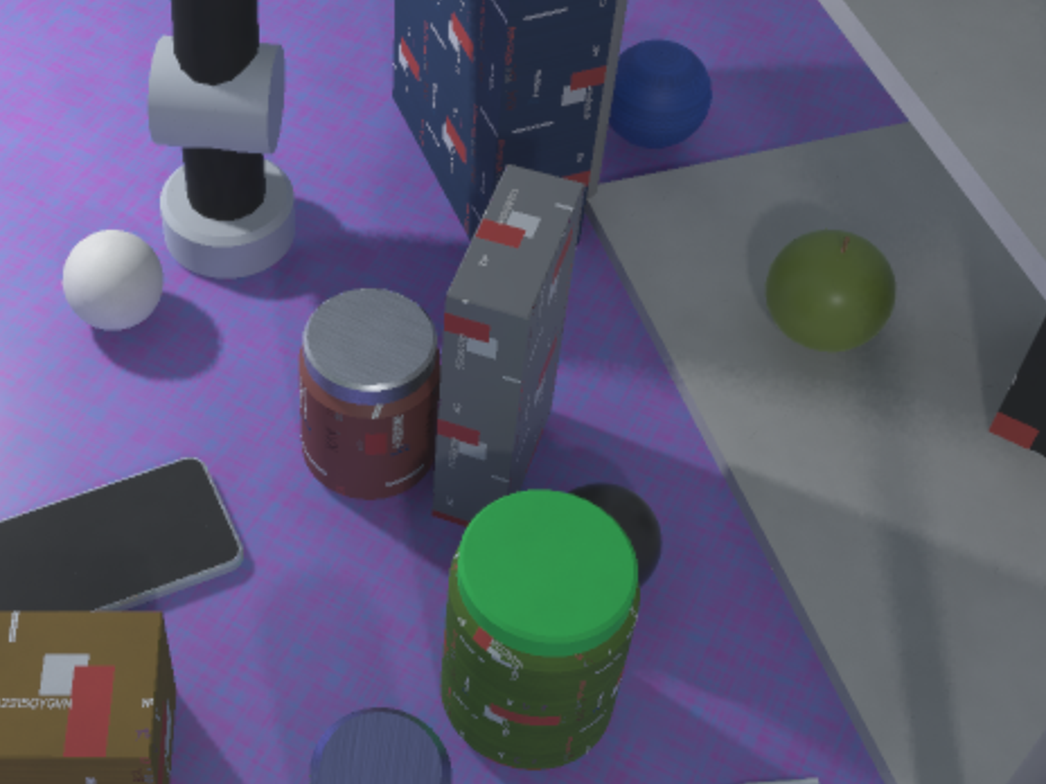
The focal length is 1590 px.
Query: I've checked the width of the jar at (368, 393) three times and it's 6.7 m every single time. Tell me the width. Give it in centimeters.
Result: I think there's been a mix-up: it looks like 6.7cm, not 6.7 m.
